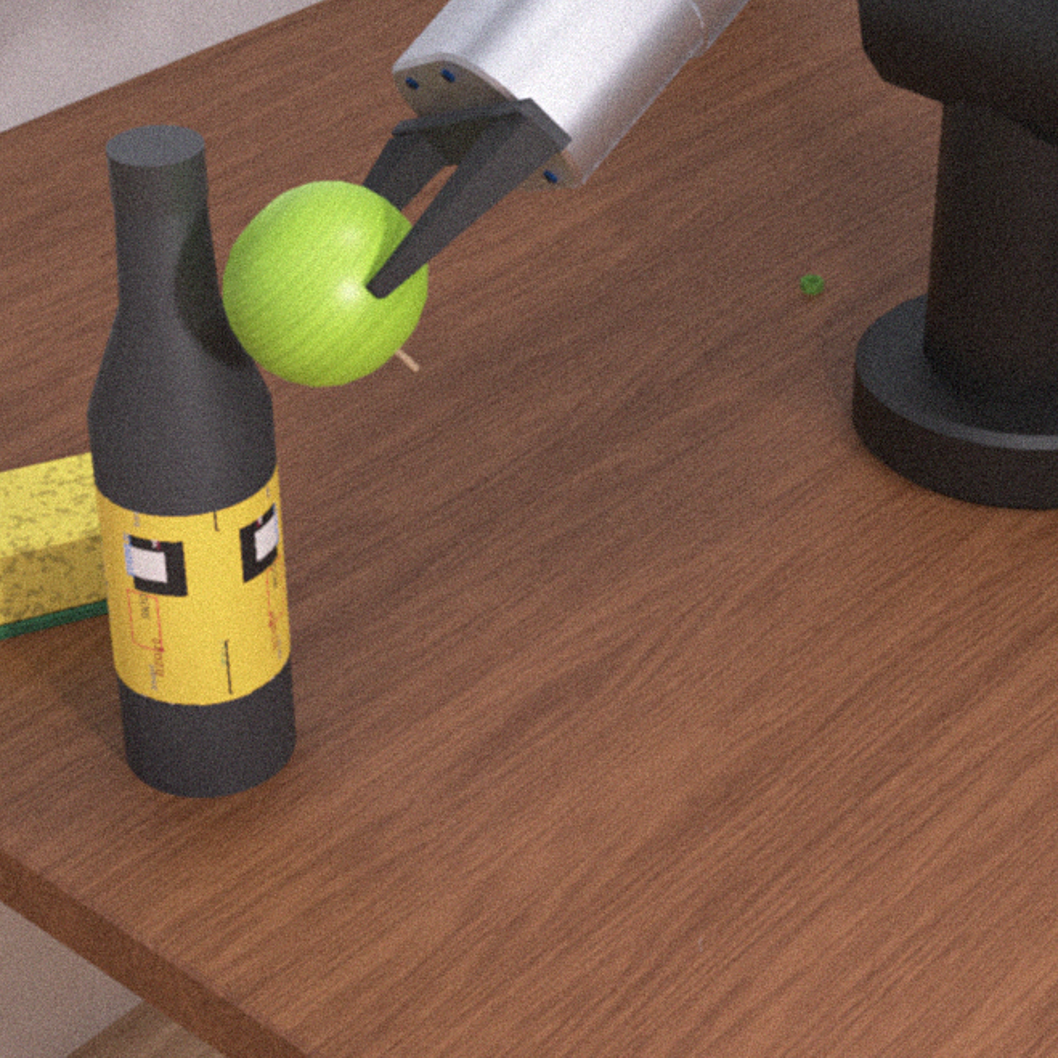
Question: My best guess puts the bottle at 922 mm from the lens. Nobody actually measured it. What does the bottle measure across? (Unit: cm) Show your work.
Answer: Distance ≈ 81.2 cm
Edge pixels: (94, 468), (275, 453)
Size in pixels = √((275 − 94)² + (468 − 453)²) = 182 px
Focal length ≈ 2530 px
Real size = distance × size in pixels / focal length = 81.2 × 182 / 2530 = 5.8 cm
